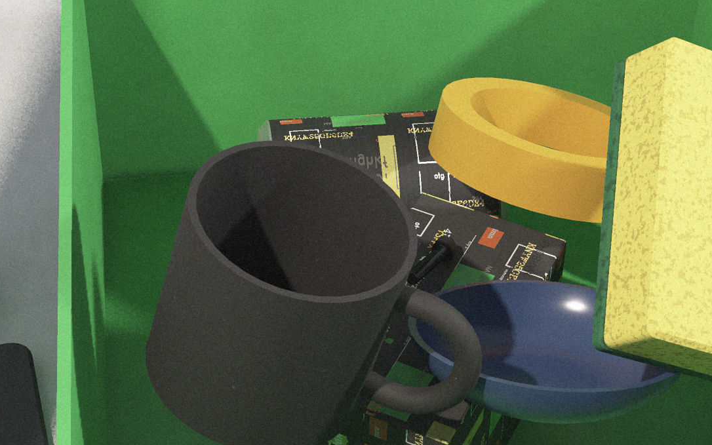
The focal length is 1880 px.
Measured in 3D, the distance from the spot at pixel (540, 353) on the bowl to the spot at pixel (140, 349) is 203 millimetres.
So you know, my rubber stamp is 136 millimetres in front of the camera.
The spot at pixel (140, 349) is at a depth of 856 millimetres.
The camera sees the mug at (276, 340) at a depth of 636 millimetres.
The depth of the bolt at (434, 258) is 773 millimetres.
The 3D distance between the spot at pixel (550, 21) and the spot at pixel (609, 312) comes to 267 millimetres.
